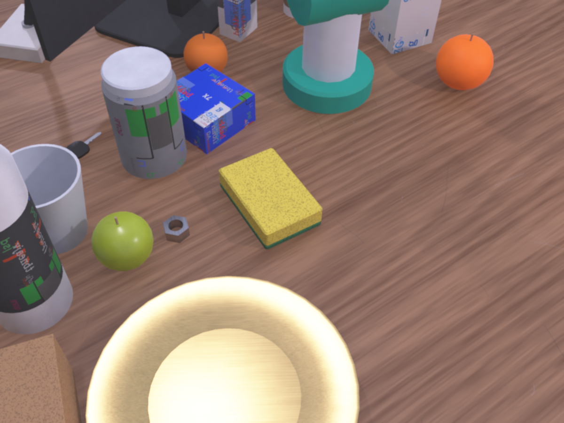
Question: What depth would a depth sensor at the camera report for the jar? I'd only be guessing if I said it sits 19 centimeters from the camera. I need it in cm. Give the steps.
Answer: Real span ≈ 7.7 cm
Edge pixels: (109, 118), (180, 107)
Apparent span = √((180 - 109)² + (118 - 107)²) = 72 px
Focal length ≈ 620 px
Distance from the camera = focal length · real span / apparent span = 620 · 7.7 / 72 = 66.3 cm
